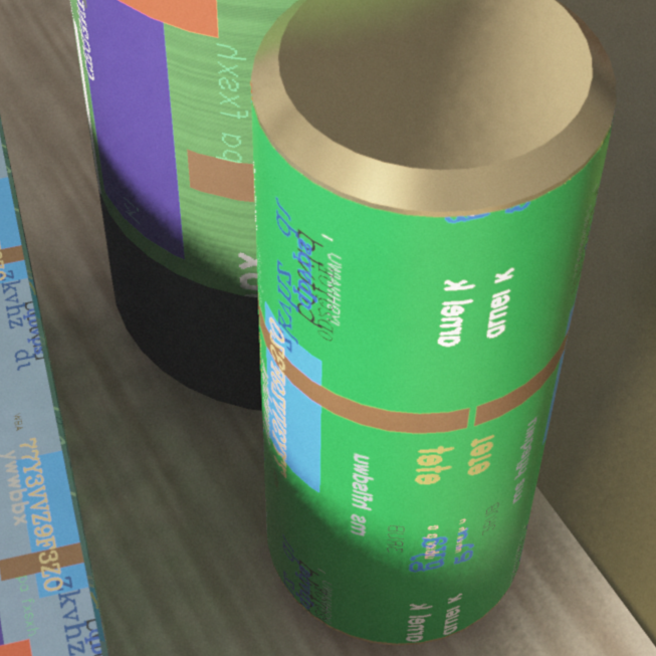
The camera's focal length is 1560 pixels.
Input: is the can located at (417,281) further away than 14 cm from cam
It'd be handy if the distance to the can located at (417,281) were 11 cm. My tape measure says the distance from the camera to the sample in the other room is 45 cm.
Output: yes
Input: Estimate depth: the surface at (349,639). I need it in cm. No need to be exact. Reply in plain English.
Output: Roughly 31 cm.
